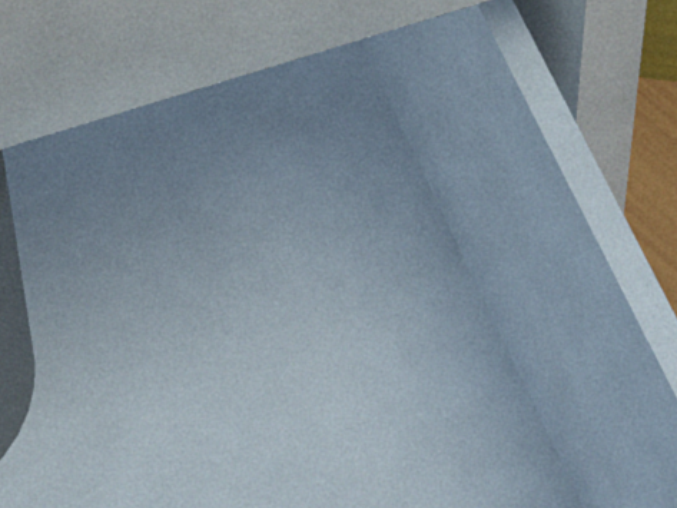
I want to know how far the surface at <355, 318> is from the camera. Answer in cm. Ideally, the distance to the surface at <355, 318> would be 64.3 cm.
It's roughly 85.4 cm from the lens.
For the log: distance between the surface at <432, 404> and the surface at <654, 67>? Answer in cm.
roughly 12.9 cm
